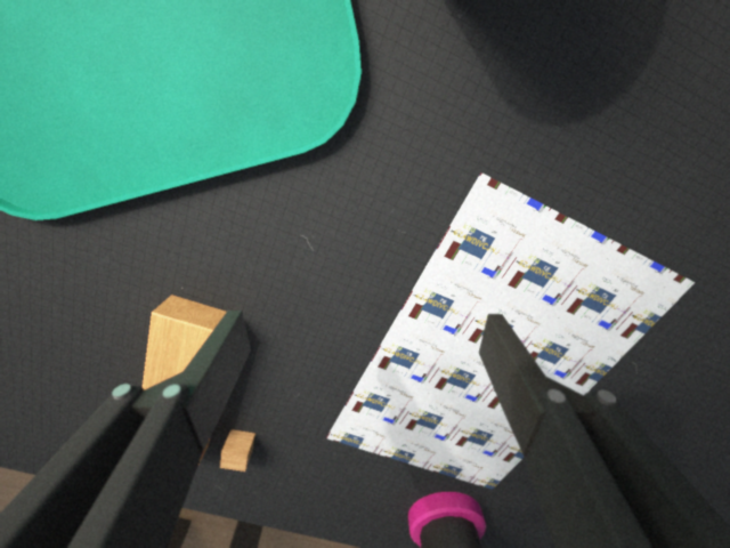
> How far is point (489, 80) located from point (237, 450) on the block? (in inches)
I'd say 15 in.
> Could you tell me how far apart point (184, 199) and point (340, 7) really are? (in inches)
I'd say 6 in.
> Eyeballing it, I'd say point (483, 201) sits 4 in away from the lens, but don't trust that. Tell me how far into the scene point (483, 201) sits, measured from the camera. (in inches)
9 in from the camera.
